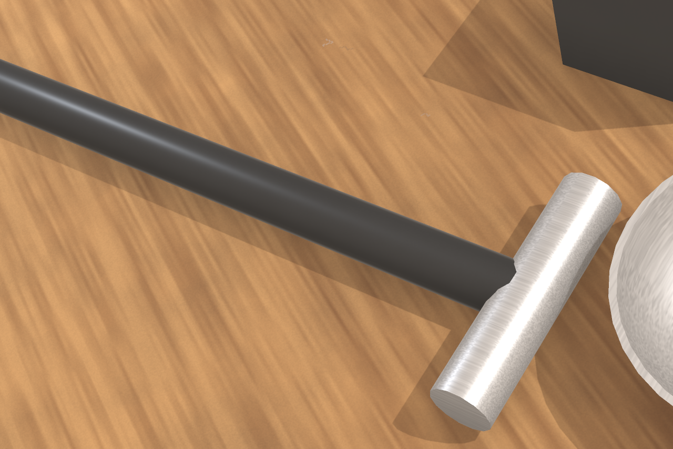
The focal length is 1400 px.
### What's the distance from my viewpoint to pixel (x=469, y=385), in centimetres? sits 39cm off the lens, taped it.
It's 39cm away.

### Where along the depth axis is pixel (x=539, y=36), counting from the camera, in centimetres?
The depth is 48.3cm.

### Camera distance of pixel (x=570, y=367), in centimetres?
40.8cm.

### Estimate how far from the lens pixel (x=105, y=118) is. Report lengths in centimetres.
48.3cm from the camera.

